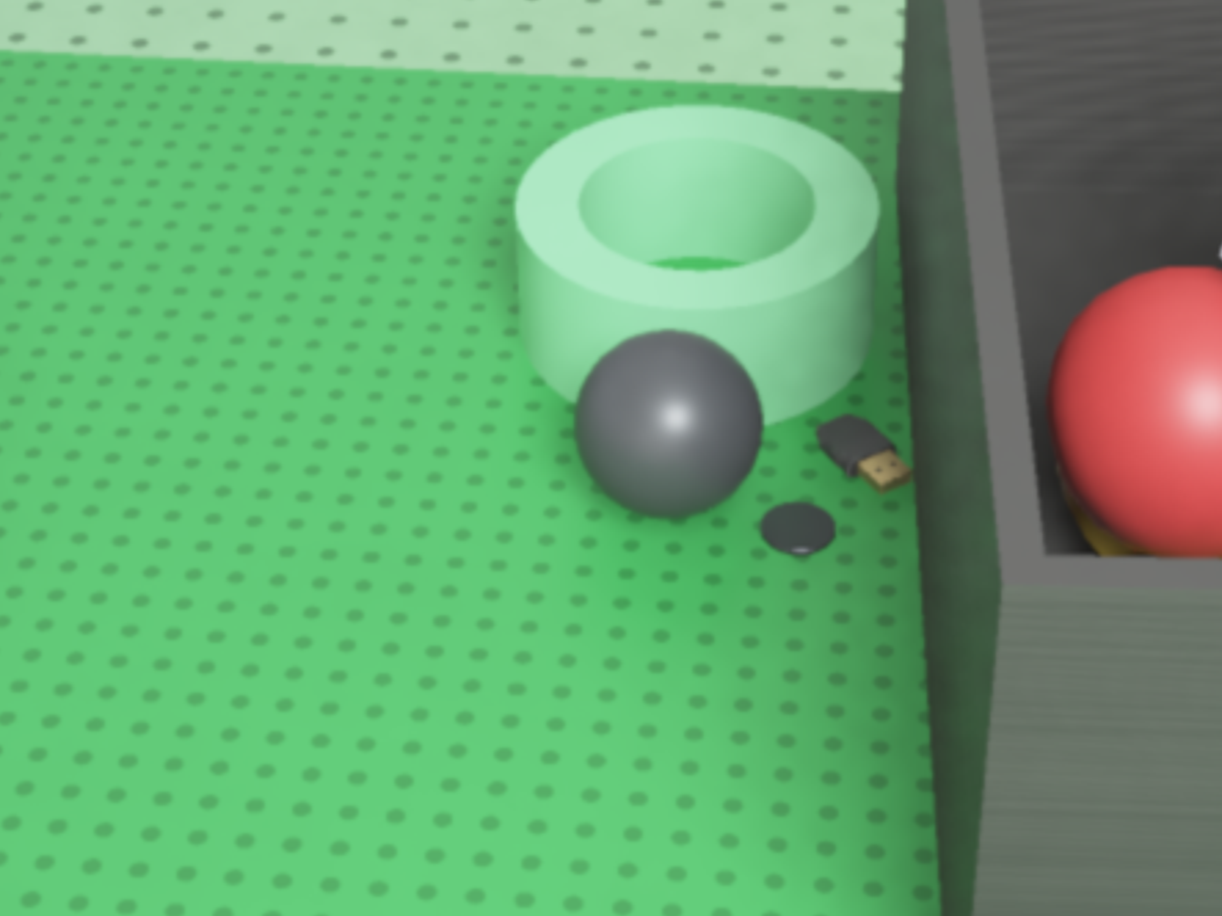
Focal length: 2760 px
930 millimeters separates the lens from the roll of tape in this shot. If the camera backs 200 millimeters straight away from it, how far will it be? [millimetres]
1130 millimeters
